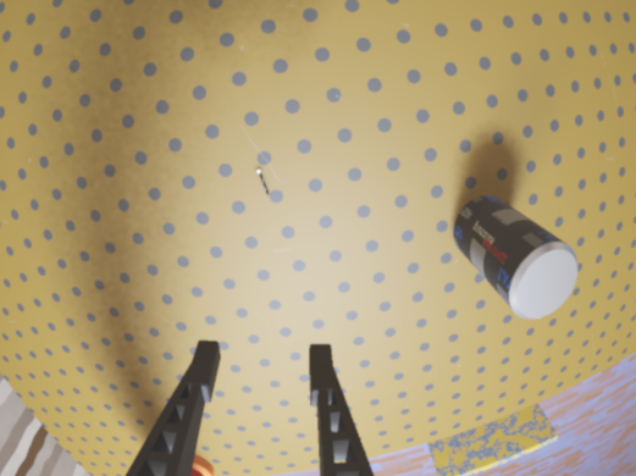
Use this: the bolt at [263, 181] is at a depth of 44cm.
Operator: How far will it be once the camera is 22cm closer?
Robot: That would be 22cm.
